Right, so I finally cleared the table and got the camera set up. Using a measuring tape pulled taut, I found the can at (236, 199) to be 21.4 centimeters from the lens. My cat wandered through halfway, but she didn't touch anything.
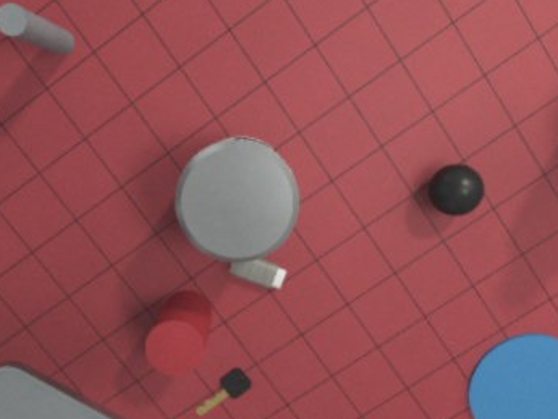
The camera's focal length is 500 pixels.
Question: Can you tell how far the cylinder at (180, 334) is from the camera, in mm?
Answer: Around 255 millimeters

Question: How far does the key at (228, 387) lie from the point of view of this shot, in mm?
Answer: Around 311 millimeters

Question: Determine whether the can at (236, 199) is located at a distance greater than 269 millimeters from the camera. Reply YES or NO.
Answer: NO

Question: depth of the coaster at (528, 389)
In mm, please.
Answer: Around 320 millimeters

